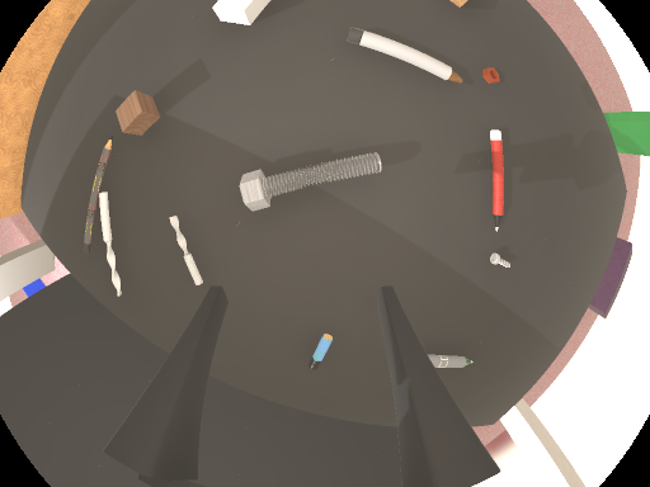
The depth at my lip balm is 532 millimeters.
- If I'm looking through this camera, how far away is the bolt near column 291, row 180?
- 155 millimeters
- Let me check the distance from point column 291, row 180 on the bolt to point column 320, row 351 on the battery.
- 159 millimeters
